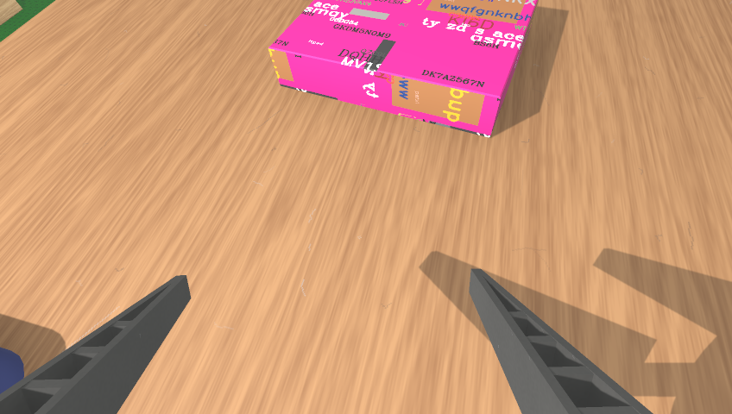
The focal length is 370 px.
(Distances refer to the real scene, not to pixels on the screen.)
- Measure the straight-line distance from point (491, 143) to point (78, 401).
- 222 mm
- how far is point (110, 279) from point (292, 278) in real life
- 99 mm
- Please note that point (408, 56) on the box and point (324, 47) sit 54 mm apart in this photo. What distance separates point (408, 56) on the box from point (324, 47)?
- 54 mm
